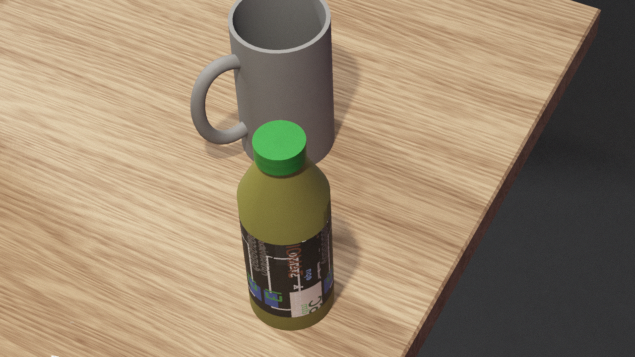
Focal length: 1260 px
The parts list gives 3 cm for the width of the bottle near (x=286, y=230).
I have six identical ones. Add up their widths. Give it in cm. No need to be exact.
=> 18 cm
